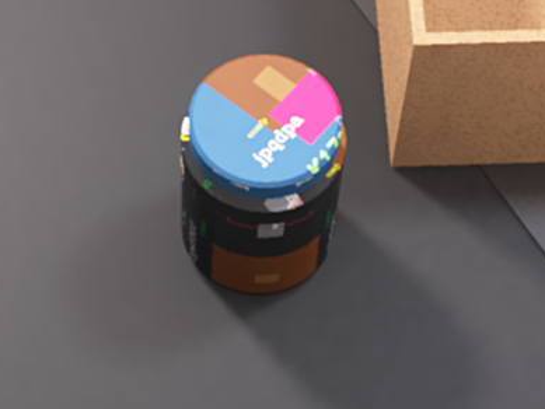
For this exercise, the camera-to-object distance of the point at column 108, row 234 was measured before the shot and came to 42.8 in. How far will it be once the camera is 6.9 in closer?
35.9 in.

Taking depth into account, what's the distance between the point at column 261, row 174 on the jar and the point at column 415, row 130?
Approx. 5.2 in.

